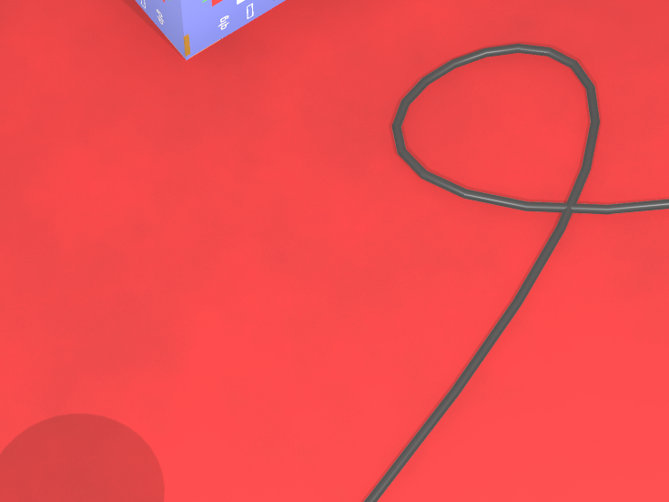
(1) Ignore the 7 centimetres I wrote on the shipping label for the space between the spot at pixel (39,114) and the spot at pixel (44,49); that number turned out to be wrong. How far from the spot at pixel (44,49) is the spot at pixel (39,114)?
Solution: about 3 centimetres
